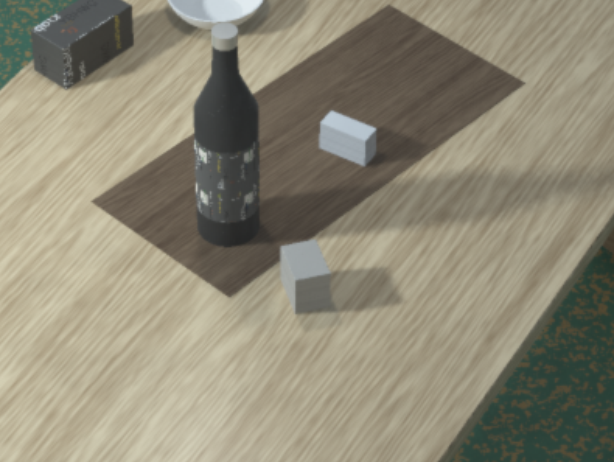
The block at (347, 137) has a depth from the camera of 2.9 m.
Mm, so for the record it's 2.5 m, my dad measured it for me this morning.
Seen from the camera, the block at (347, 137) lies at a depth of 2.5 m.
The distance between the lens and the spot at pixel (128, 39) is 2.6 m.
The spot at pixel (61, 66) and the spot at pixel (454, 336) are 0.6 m apart.
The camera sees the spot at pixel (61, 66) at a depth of 2.6 m.
